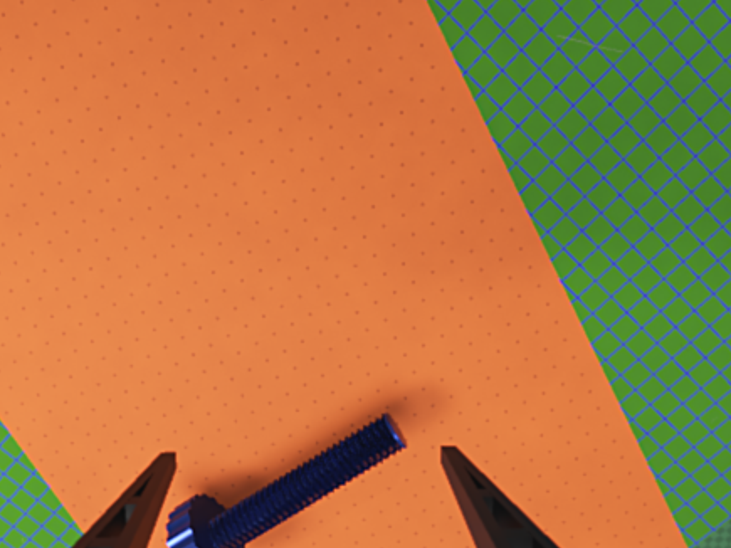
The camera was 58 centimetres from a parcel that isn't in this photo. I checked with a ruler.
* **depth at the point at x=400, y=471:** 30.5 centimetres
